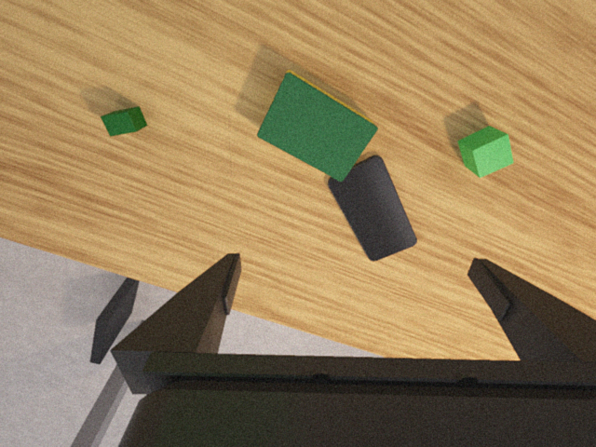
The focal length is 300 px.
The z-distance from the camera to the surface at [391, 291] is 0.48 m.
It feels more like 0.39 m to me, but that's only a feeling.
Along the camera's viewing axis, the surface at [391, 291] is 0.48 m out.
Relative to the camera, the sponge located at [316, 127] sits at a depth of 0.31 m.
